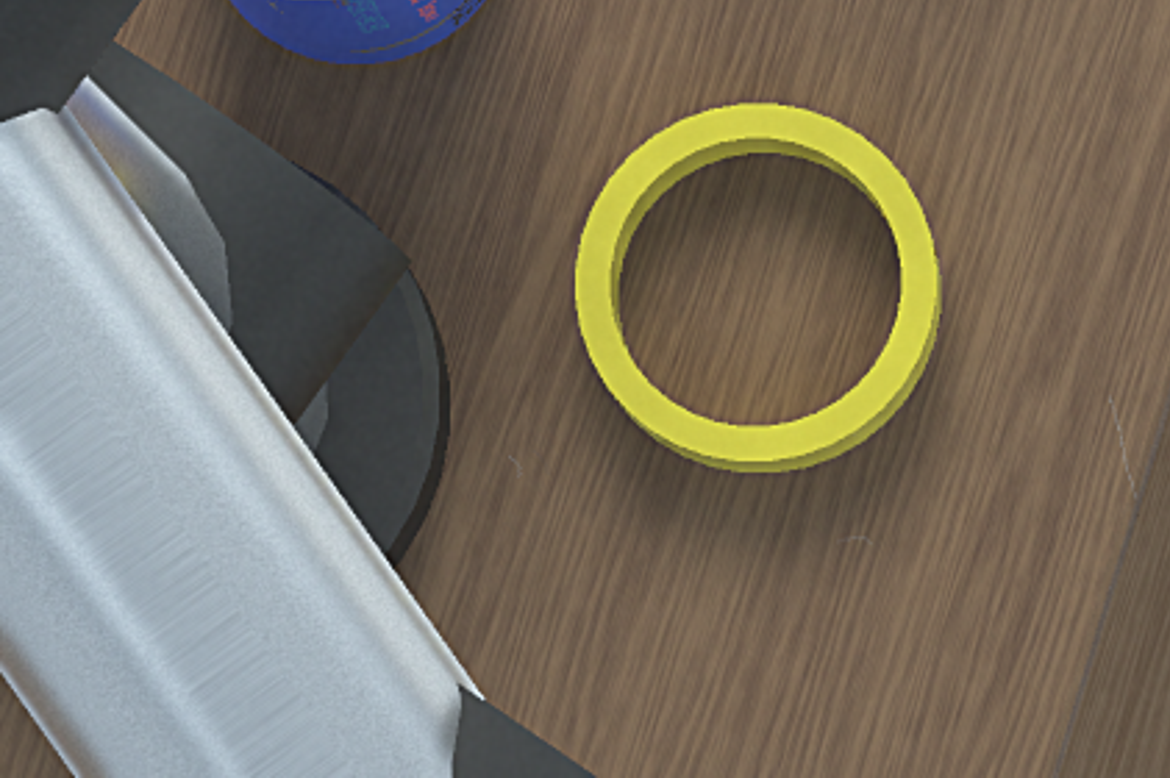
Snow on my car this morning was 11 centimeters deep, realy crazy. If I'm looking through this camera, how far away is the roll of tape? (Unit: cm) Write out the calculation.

True size ≈ 9.4 cm
Opposite edges: (586, 345), (929, 231)
Apparent size = √((929 - 586)² + (345 - 231)²) = 361 px
Focal length ≈ 8800 px
Distance from the camera = focal length · true size / apparent size = 8800 · 9.4 / 361 = 229.1 cm
